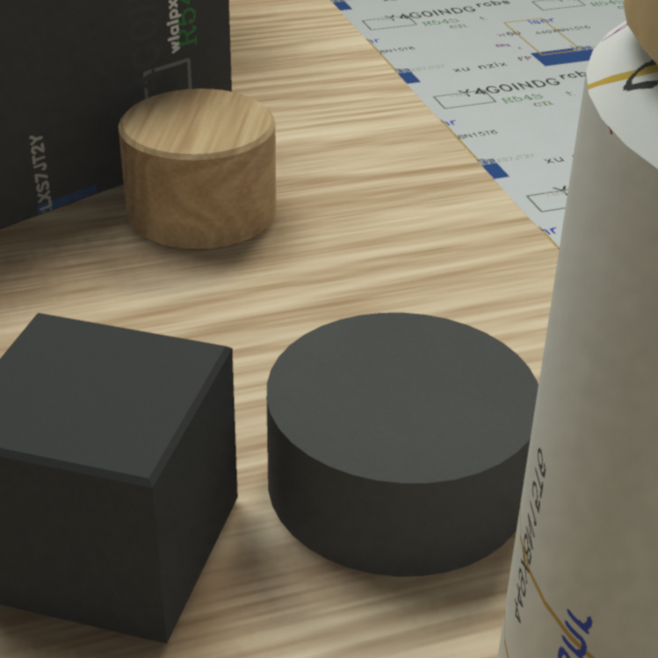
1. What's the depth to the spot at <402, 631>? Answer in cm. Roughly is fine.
19
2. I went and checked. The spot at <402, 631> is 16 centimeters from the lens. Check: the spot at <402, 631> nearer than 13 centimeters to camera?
nope
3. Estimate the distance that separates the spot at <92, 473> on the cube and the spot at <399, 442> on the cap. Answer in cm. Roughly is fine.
4
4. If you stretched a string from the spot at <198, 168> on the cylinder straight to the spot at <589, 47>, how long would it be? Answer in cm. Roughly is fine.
146
